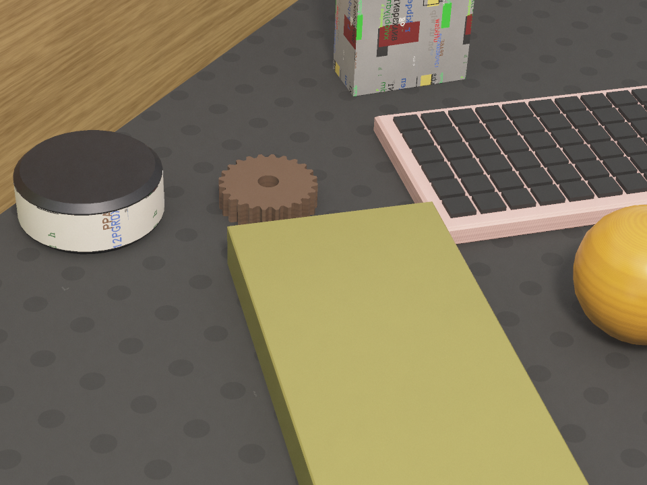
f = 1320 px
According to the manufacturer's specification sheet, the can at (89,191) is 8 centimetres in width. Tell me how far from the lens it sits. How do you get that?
True span ≈ 8.0 cm, as given
Opposite edges: (15, 195), (163, 188)
Span in the image = √((163 - 15)² + (195 - 188)²) = 148 px
Depth = focal length × true span / span in the image = 1320 × 8.0 / 148 = 71.4 cm
